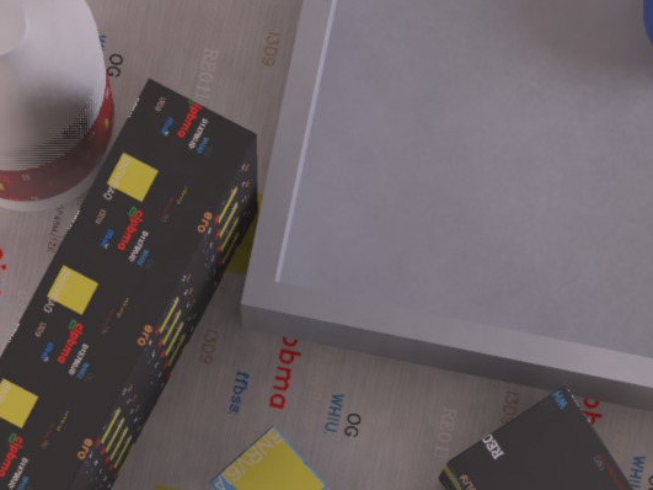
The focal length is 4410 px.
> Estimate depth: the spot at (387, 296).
2.22 meters
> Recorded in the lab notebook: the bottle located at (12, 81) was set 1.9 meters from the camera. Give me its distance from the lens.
1.9 meters
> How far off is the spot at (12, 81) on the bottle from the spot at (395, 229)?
0.32 meters
